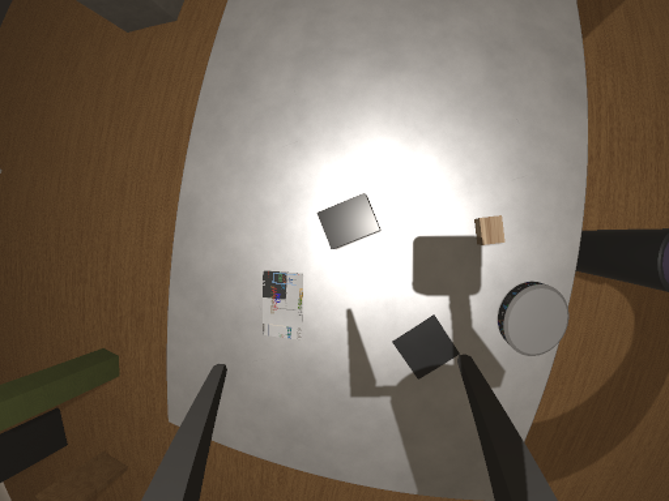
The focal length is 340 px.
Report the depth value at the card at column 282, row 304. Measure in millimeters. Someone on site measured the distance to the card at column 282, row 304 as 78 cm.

780 mm.

